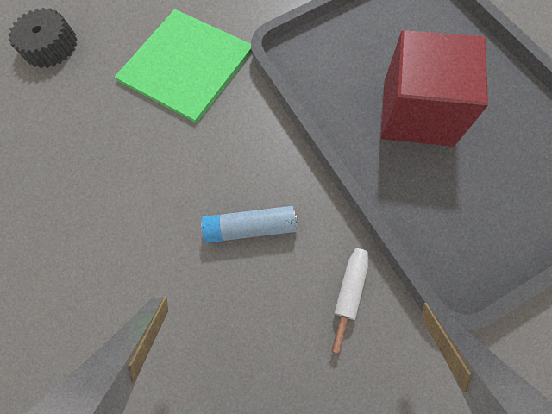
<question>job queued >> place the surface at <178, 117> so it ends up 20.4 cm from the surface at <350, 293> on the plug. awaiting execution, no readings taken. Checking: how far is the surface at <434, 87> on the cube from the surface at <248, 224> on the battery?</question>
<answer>11.4 cm</answer>
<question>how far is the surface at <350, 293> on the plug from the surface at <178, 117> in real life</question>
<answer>15 cm</answer>
